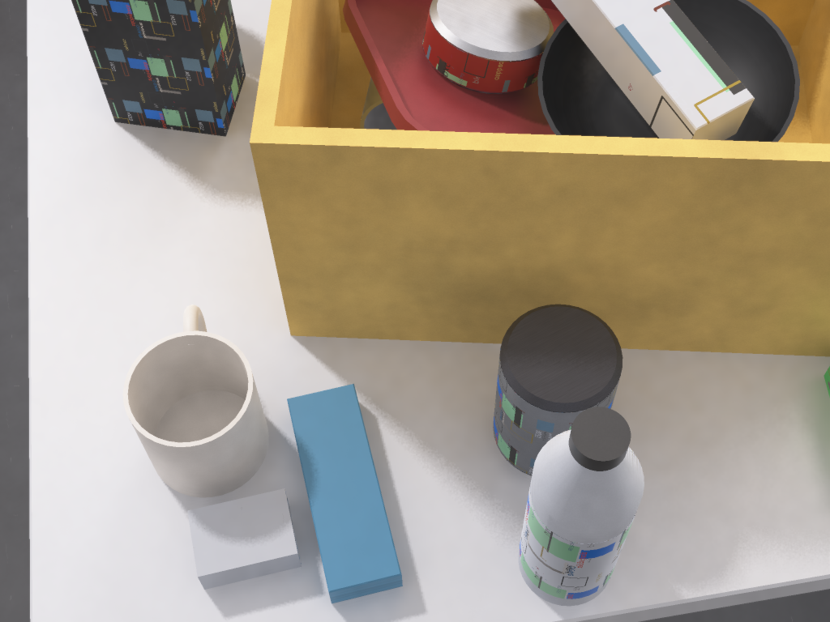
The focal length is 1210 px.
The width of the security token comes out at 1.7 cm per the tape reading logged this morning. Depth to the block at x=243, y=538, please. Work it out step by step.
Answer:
True span ~ 6.3 cm
Edge pixels: (194, 550), (293, 527)
Span in the image = sqrt((293 - 194)**2 + (550 - 527)**2) = 102 px
Distance from the camera = focal length * true span / span in the image = 1210 * 6.3 / 102 = 74.7 cm
